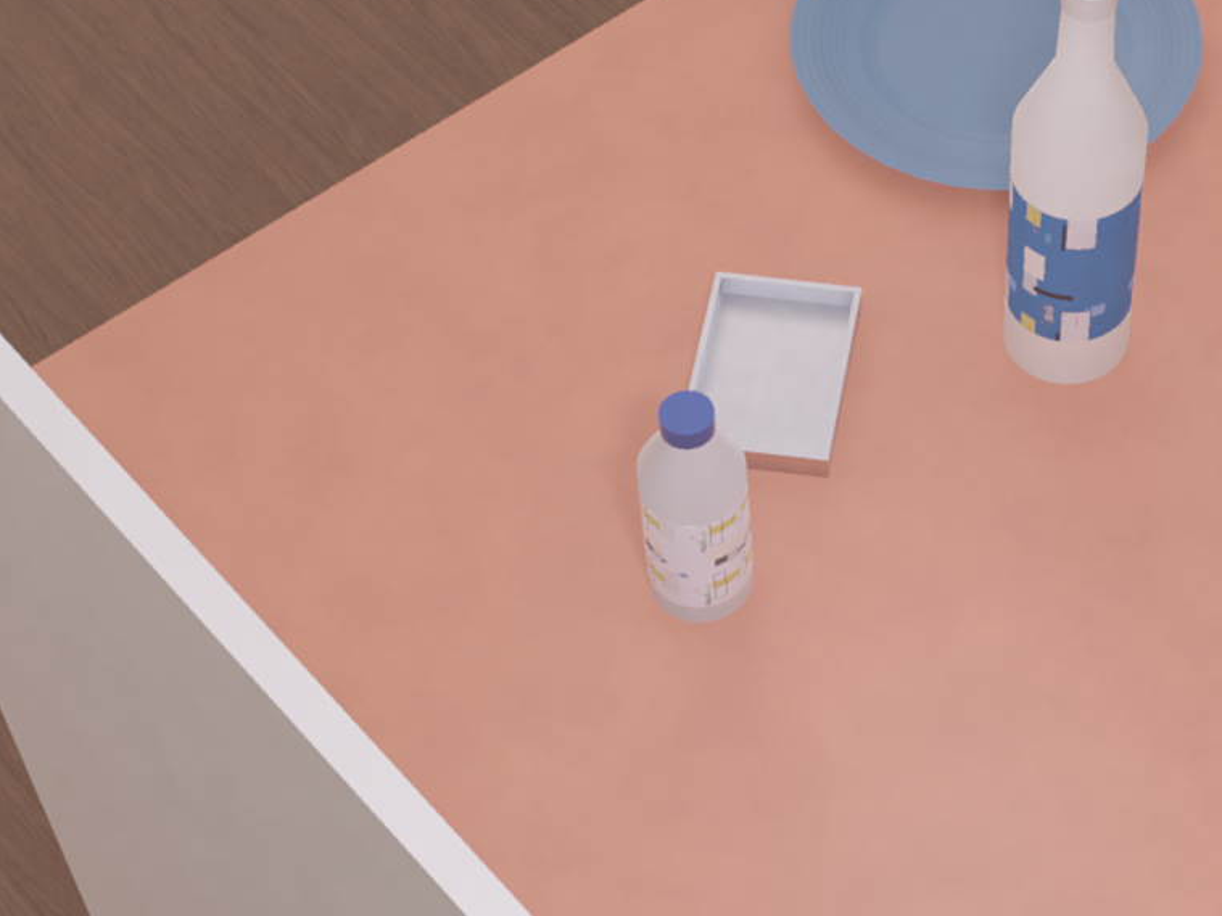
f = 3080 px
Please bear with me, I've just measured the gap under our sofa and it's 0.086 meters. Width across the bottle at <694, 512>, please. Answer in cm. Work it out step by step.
Distance from the camera ≈ 165.9 cm
Edges: (640, 511), (748, 500)
Apparent size = √((748 − 640)² + (511 − 500)²) = 109 px
Physical size = distance from the camera × apparent size ÷ focal length = 165.9 × 109 ÷ 3080 = 5.9 cm
